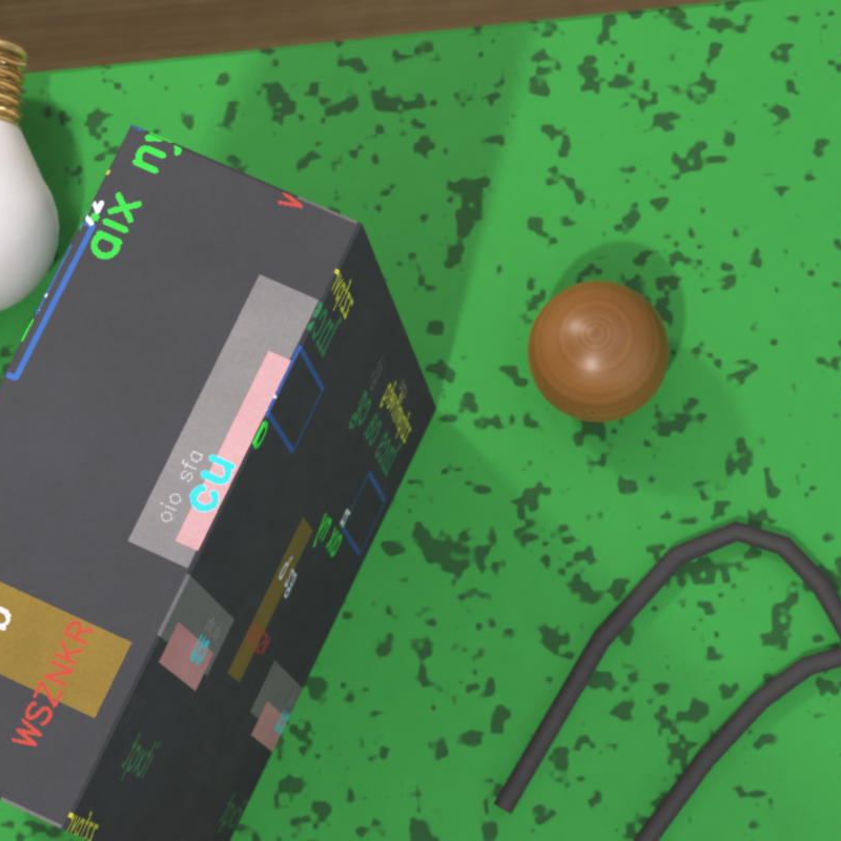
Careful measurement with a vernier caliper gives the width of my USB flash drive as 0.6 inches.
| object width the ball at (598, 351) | 1.7 inches. |
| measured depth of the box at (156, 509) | 27.8 inches. |
